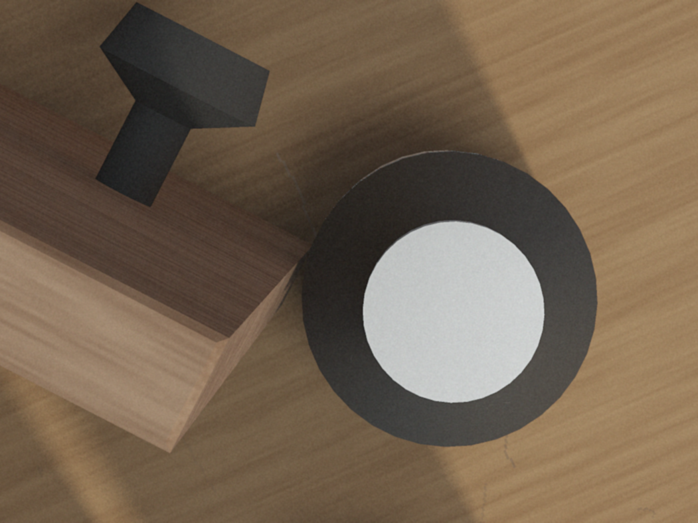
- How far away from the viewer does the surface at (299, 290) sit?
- 30 in
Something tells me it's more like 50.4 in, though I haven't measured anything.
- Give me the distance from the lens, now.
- 30 in
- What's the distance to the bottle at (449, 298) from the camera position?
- 23.5 in
